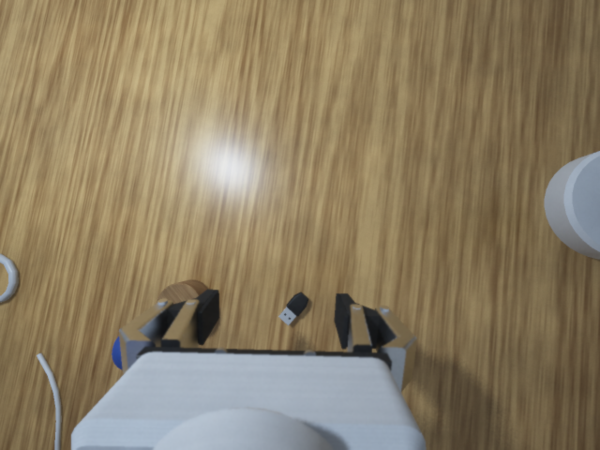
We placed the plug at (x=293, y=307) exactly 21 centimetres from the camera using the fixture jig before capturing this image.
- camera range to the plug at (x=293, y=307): 21 centimetres.
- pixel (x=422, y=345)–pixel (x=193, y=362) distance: 19.6 centimetres.
